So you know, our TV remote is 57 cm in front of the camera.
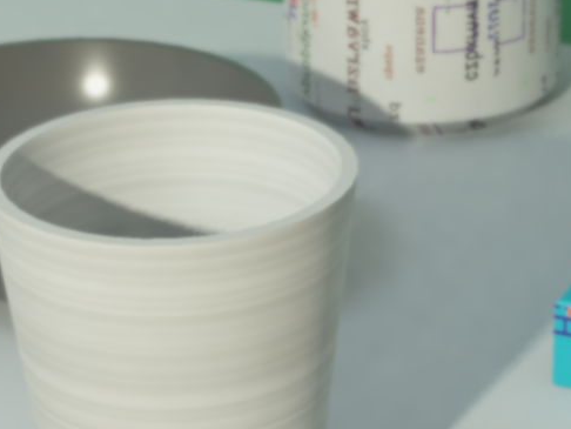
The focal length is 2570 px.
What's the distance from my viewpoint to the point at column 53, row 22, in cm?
80 cm
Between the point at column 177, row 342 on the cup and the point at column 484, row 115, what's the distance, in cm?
26.5 cm
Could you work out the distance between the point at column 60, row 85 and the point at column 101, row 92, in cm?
1.1 cm
